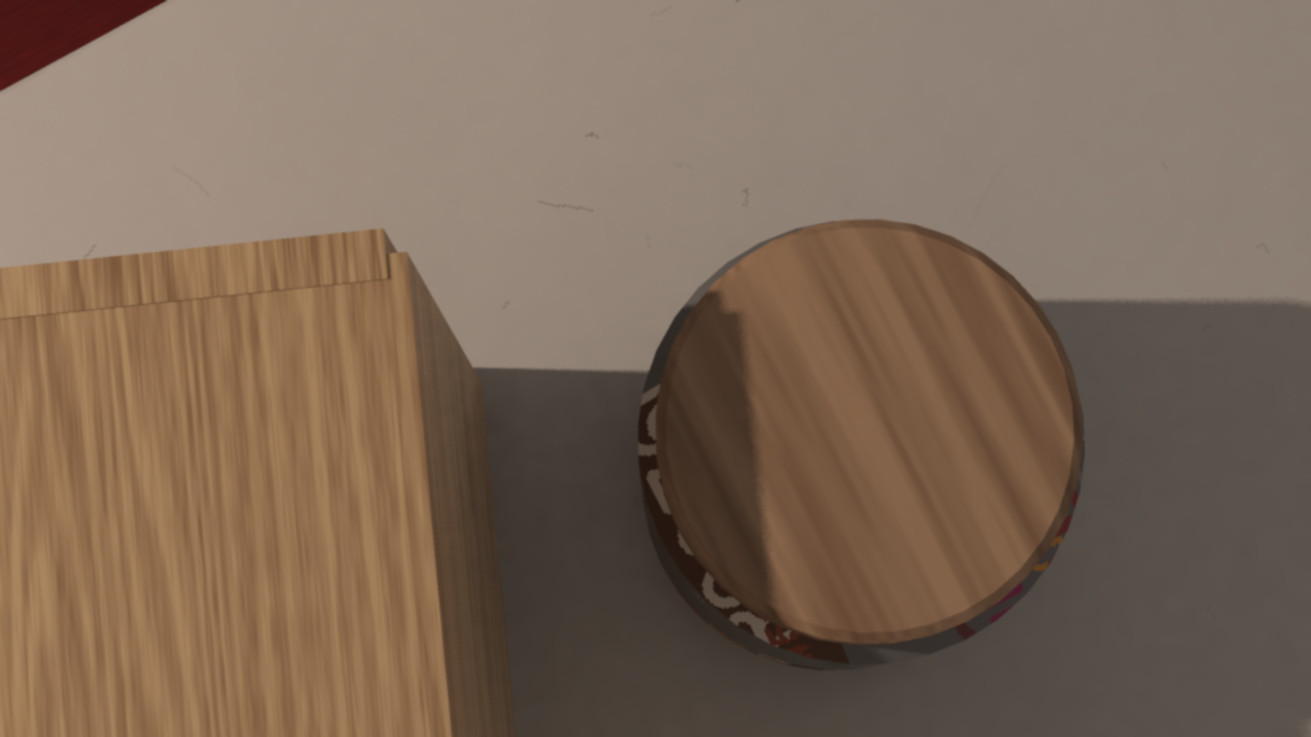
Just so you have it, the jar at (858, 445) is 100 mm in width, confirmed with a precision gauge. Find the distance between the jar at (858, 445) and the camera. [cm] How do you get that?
Real size = 10.0 cm (from the question)
Edge pixels: (641, 485), (1078, 398)
Size in the image = sqrt((1078 - 641)^2 + (485 - 398)^2) = 446 px
Focal length: about 2420 px
Depth = focal length * real size / size in the image = 2420 * 10.0 / 446 = 54.3 cm
